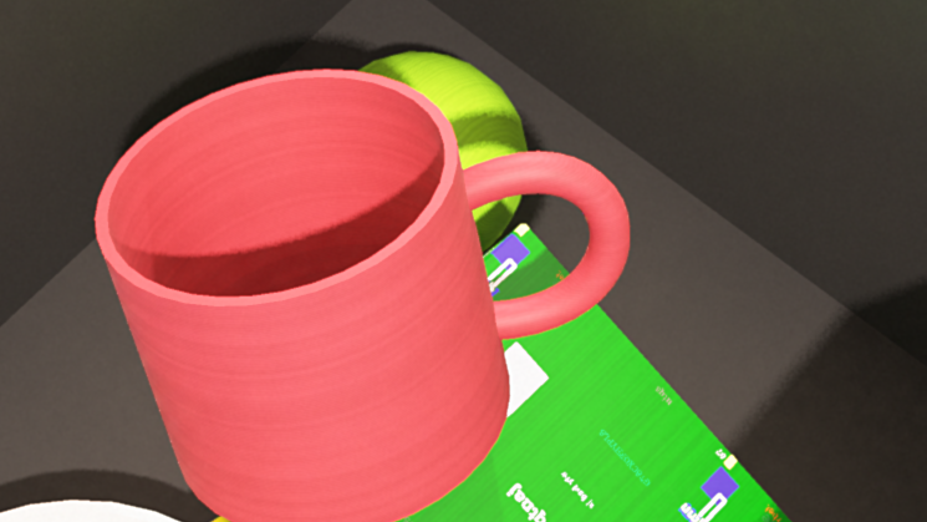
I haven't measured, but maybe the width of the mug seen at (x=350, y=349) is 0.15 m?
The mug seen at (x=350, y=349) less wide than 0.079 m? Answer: no
